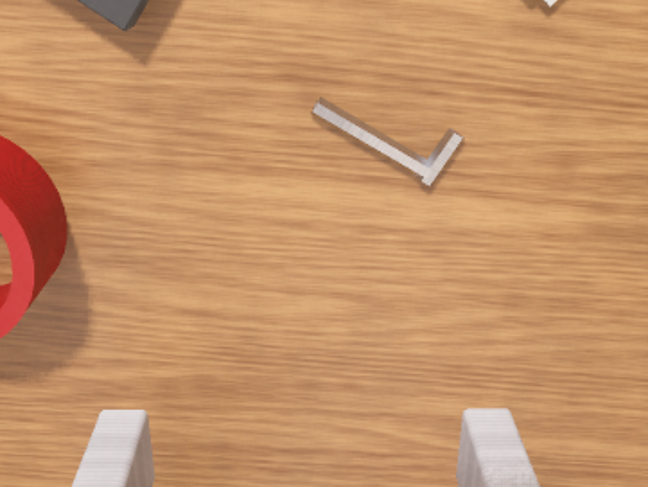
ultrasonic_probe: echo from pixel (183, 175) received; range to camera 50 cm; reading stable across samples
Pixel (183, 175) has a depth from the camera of 50 cm.
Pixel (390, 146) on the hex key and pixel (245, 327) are 17 cm apart.
